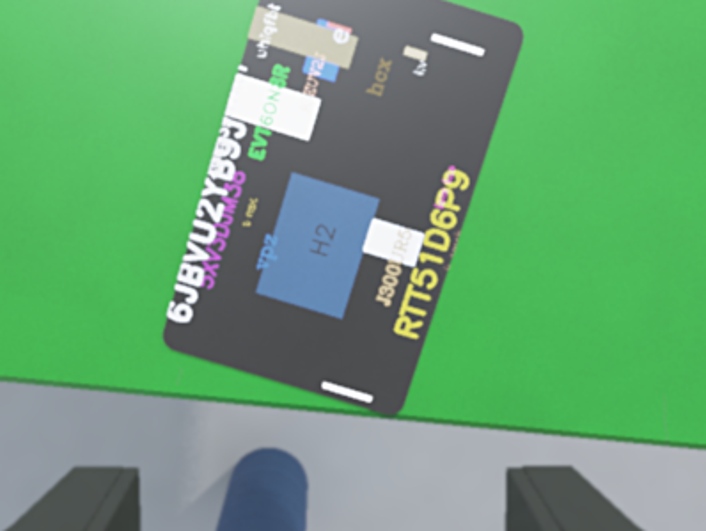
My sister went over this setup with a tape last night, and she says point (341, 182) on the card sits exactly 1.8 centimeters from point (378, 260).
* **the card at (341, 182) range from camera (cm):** 18.6
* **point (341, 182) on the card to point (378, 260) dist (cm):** 1.8
